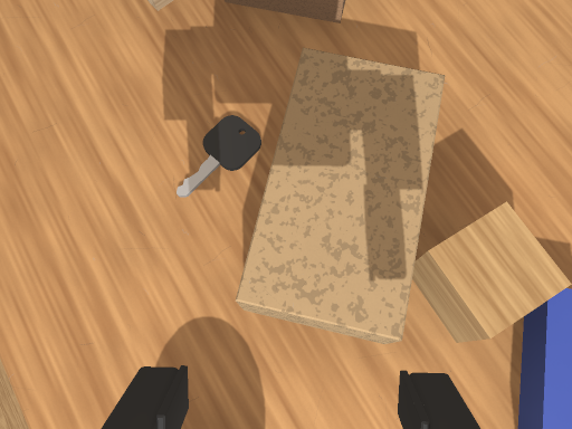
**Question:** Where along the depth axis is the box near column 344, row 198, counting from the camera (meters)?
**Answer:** 0.22 metres

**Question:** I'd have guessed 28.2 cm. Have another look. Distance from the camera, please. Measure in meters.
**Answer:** 0.22 metres

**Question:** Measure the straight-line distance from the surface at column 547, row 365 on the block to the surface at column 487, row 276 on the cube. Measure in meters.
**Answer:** 0.052 metres

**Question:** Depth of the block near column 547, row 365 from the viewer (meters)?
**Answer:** 0.215 metres

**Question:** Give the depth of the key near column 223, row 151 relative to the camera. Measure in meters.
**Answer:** 0.269 metres

